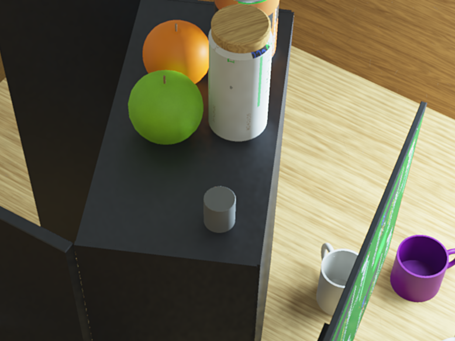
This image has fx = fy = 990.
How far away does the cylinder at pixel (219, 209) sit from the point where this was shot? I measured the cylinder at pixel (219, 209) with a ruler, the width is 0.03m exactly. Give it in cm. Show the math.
Physical size = 3.0 cm (your figure)
Edges: (203, 209), (234, 209)
Apparent size = 234 - 203 = 31 px
Depth = focal length * physical size / apparent size = 990 * 3.0 / 31 = 95.8 cm
